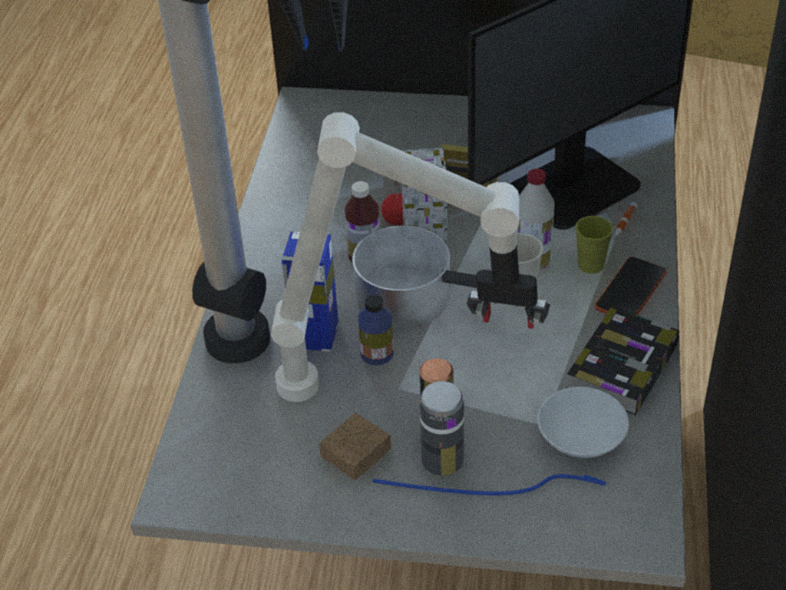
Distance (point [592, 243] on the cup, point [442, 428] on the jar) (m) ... 0.5
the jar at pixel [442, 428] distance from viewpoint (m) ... 2
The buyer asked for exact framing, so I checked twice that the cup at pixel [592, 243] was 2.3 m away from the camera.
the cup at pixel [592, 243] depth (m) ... 2.3
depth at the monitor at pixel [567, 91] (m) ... 2.4
